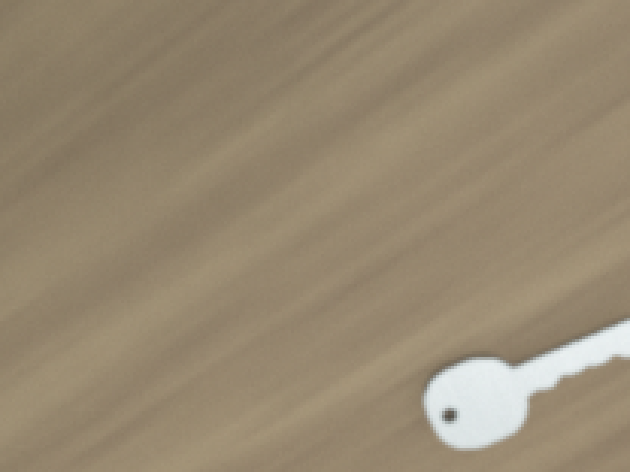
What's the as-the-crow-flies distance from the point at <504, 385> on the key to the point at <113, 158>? 9.7 centimetres.
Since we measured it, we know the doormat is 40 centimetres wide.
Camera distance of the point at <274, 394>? 22.3 centimetres.
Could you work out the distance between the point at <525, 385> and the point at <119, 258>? 9.2 centimetres.
